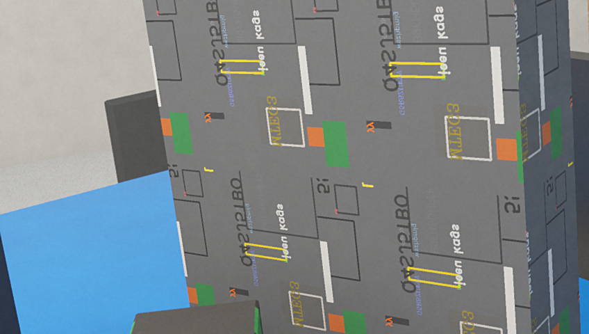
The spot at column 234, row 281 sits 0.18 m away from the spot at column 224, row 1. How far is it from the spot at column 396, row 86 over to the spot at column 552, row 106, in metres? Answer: 0.082 m
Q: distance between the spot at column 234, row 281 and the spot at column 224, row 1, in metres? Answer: 0.18 m
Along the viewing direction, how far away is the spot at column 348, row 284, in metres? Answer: 0.591 m
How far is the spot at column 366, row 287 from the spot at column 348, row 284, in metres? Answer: 0.012 m
